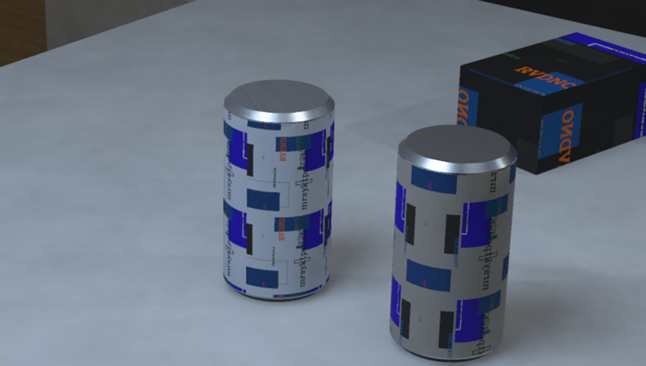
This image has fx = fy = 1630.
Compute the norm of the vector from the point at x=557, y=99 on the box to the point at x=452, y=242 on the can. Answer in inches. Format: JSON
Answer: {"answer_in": 12.1}
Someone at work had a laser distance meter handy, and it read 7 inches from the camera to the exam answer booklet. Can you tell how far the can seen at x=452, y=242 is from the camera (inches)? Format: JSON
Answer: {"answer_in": 35.1}
